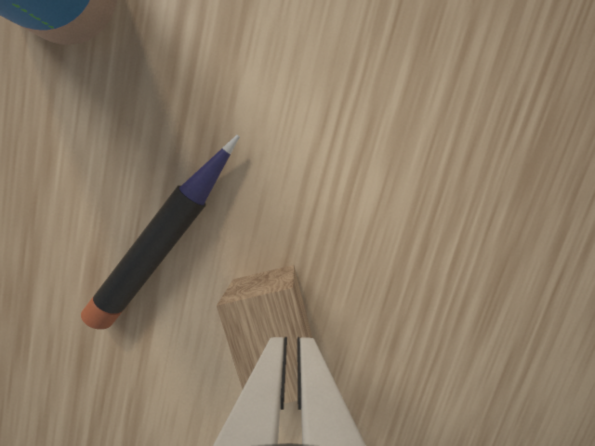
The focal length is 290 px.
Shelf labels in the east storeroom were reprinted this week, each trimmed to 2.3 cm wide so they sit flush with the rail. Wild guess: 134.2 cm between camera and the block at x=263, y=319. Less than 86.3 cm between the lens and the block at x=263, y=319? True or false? true
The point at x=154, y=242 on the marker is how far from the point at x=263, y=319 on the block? 6.7 cm
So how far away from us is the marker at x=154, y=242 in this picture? 14.6 cm
